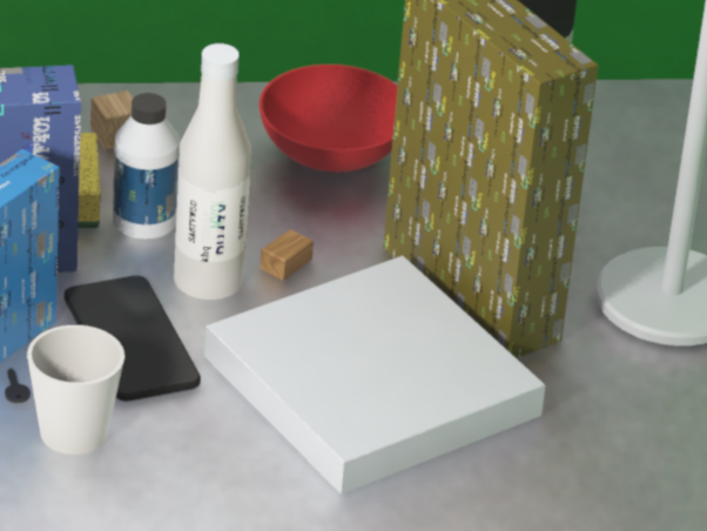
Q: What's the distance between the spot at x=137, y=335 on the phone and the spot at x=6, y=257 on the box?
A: Roughly 0.15 m in a straight line.
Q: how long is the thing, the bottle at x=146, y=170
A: I'd say 0.13 m.
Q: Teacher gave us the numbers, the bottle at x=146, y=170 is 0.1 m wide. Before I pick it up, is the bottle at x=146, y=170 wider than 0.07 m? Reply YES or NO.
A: YES.
